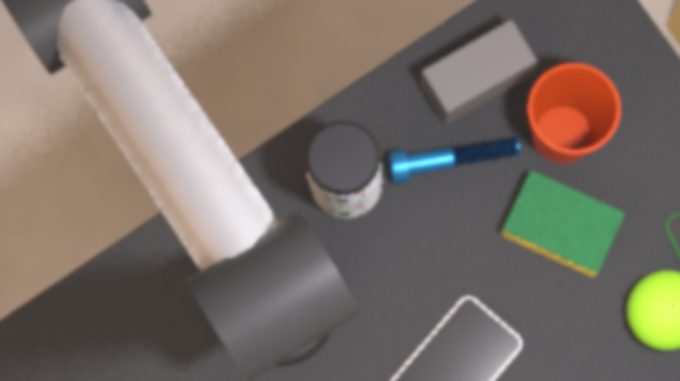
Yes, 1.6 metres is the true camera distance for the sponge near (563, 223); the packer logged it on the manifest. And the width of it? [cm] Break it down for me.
Distance = 160.0 cm (from the question)
Opposite edges: (548, 256), (577, 193)
Span in the image = sqrt((577 - 548)^2 + (256 - 193)^2) = 69 px
Focal length ≈ 1640 px
Actual span = distance * span in the image / focal length = 160.0 * 69 / 1640 = 6.7 cm
